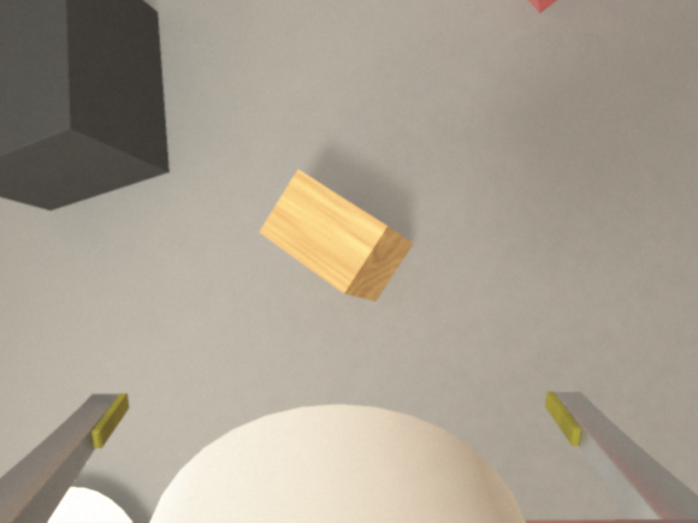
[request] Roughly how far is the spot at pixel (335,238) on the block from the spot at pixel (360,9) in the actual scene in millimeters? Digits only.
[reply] 178
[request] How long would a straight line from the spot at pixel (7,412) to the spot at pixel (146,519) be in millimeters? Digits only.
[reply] 164
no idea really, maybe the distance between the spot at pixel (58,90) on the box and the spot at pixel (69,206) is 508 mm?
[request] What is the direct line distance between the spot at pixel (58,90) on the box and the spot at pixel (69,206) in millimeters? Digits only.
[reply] 137
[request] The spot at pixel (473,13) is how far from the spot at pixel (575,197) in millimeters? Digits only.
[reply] 135
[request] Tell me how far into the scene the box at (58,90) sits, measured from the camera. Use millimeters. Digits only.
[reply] 351
